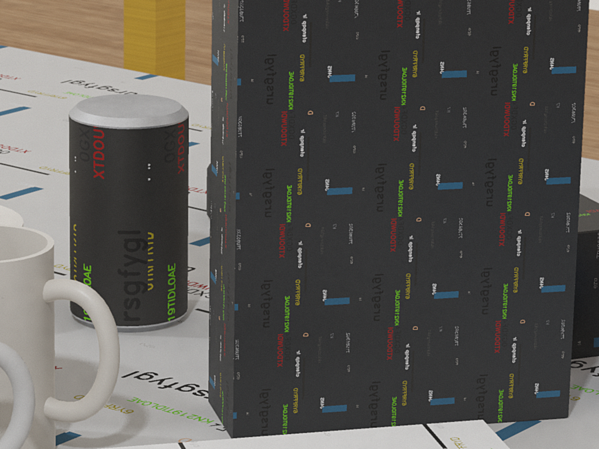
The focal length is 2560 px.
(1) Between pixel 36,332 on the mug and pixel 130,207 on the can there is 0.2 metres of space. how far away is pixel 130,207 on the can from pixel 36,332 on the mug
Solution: 0.2 metres
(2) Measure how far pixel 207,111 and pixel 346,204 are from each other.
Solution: 0.7 metres
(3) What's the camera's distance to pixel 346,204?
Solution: 1.25 metres
